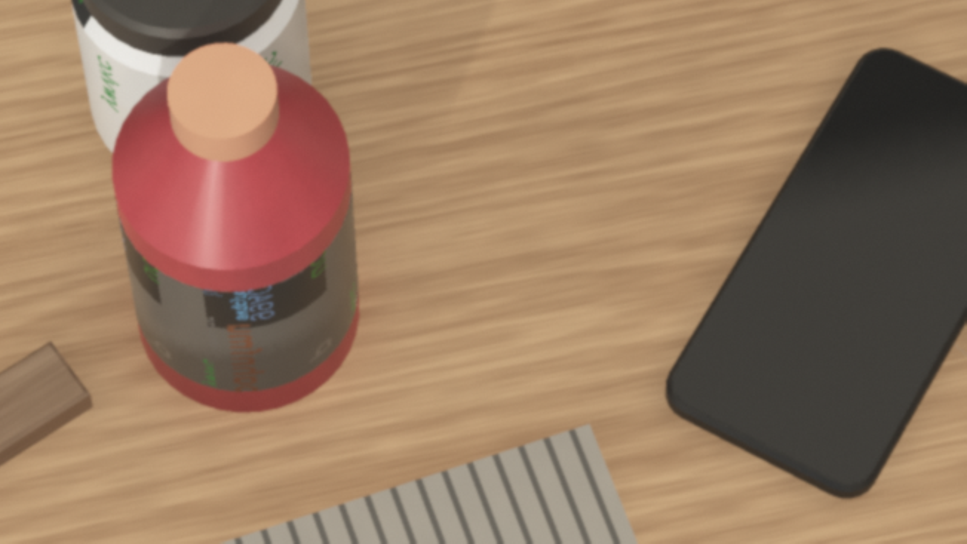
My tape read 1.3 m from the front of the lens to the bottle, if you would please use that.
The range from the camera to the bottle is 1.3 m.
